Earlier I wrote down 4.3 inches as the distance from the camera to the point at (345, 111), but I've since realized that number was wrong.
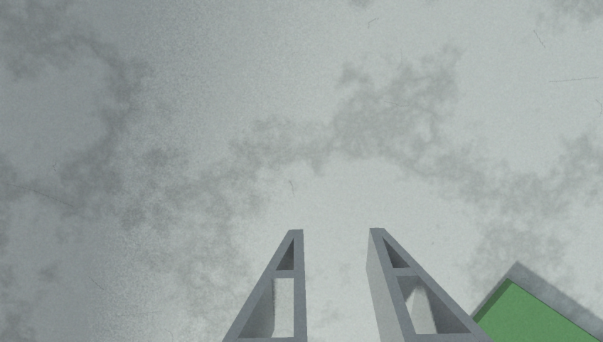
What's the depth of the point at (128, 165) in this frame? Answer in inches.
5.4 inches
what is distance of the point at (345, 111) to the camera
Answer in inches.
5.4 inches
